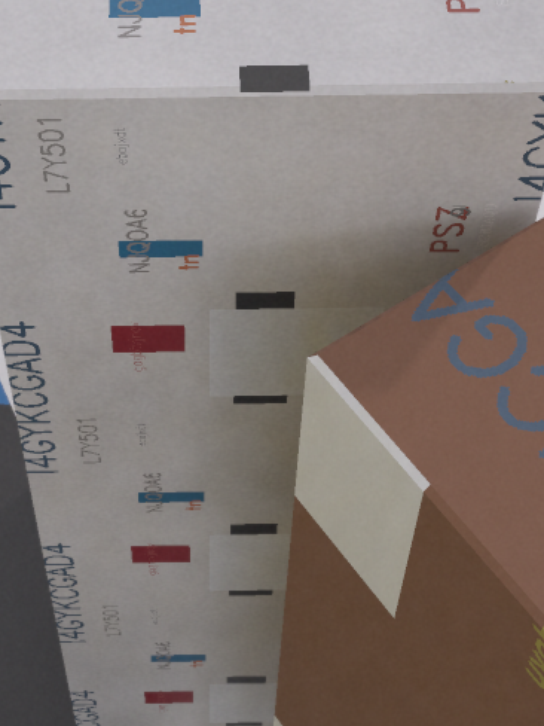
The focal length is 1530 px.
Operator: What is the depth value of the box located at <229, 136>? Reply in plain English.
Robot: That's 171 millimeters.
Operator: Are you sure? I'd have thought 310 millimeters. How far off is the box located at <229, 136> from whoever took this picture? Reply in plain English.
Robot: Roughly 171 millimeters.
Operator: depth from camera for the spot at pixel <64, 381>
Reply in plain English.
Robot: The spot at pixel <64, 381> sits about 212 millimeters away.
